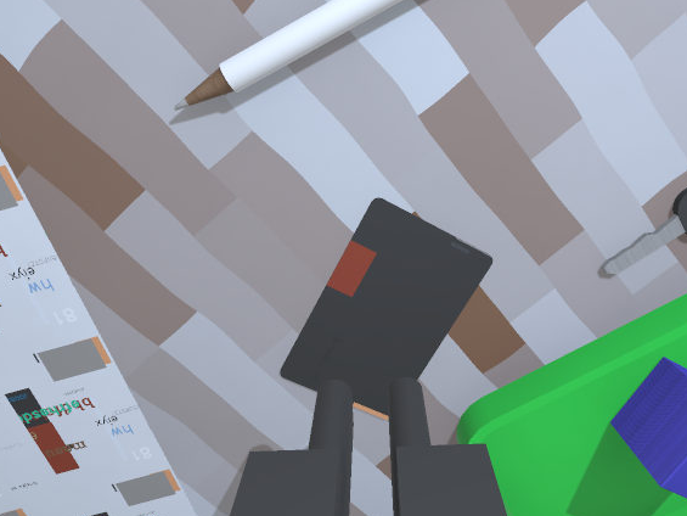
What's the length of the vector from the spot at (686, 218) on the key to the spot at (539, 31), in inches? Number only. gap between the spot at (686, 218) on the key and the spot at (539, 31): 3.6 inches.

3.6

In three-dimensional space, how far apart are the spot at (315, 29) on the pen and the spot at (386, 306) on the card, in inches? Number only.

4

